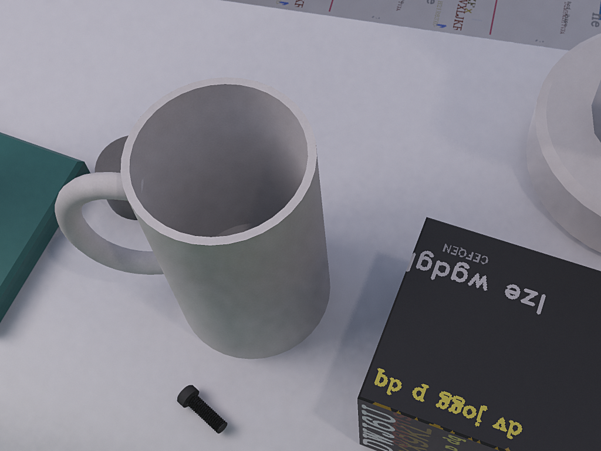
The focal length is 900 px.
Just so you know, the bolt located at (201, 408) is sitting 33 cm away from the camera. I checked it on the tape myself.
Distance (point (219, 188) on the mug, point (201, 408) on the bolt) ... 8 cm.
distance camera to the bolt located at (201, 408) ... 33 cm.
